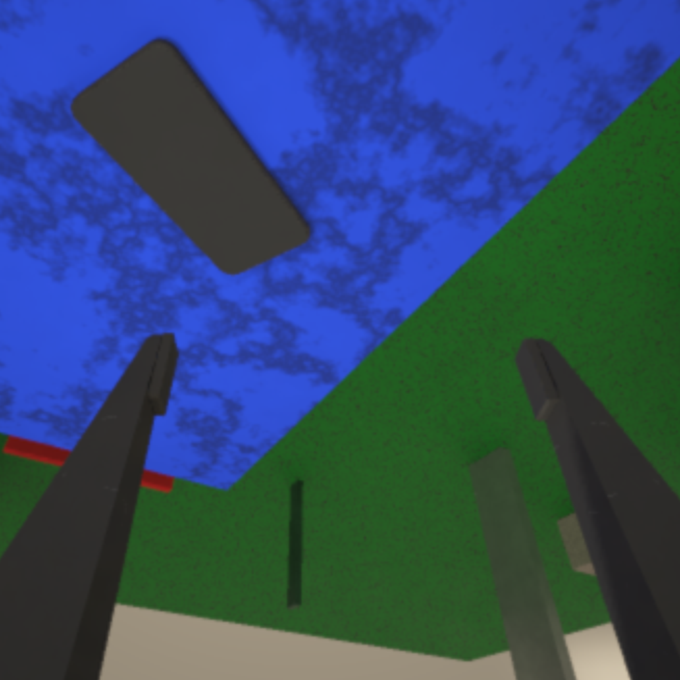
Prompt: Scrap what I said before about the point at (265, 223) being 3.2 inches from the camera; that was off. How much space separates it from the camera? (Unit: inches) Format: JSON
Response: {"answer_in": 14.1}

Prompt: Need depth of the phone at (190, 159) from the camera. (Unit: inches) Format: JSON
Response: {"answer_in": 12.4}

